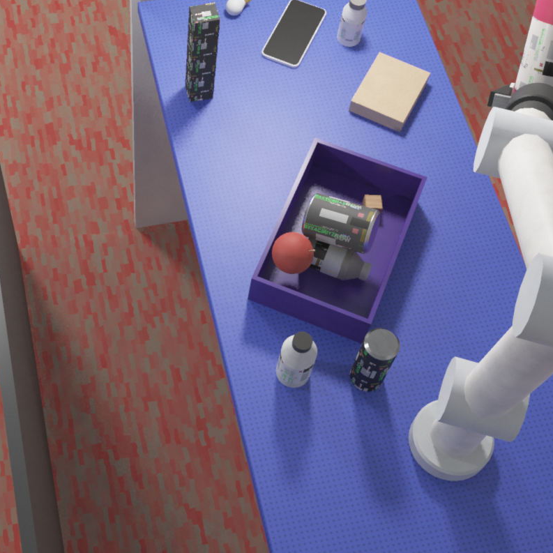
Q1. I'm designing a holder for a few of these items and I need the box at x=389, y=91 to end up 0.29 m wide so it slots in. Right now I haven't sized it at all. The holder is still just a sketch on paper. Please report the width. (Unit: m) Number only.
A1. 0.1

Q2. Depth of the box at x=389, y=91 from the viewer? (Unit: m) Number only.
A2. 1.9

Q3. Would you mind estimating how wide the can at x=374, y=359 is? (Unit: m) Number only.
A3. 0.05

